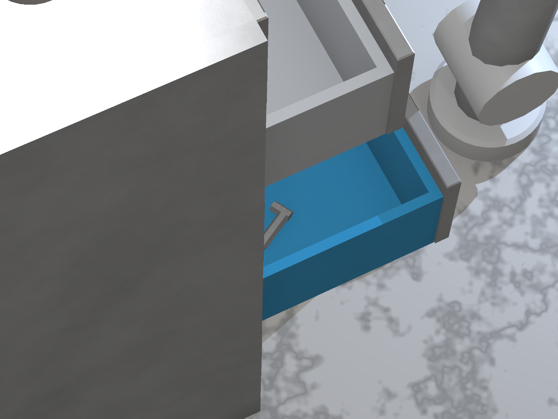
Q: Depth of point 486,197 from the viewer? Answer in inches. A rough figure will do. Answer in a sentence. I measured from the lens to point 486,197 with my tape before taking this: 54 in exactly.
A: The depth is 54 in.
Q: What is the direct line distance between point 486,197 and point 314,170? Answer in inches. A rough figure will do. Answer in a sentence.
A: I get 7 in.
